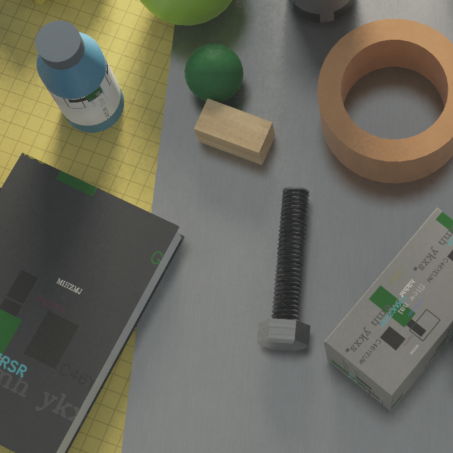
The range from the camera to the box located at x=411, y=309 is 835mm.
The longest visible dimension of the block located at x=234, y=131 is 55mm.
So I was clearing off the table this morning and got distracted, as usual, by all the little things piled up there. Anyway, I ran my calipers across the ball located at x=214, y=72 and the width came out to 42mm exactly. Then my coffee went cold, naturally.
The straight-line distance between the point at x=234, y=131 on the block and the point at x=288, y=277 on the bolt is 114mm.
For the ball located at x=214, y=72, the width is 42mm.
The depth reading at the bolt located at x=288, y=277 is 886mm.
